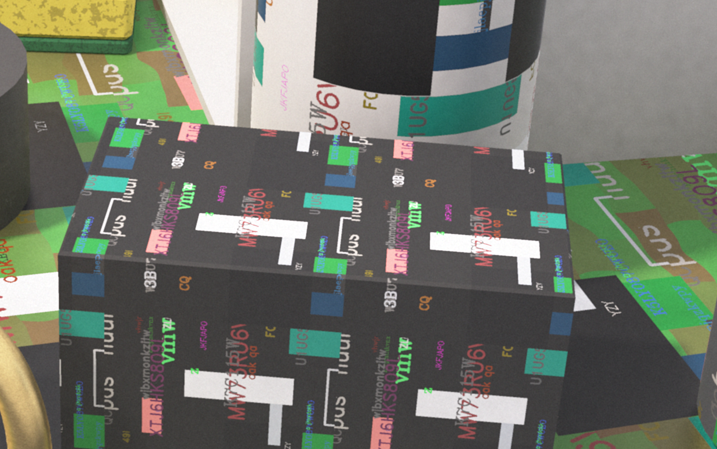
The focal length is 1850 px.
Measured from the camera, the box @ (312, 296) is 45.3 centimeters away.
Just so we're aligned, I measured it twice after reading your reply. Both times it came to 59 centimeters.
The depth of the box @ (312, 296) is 59 centimeters.
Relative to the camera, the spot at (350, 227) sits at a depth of 61.2 centimeters.
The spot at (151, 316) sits 59.7 centimeters from the camera.
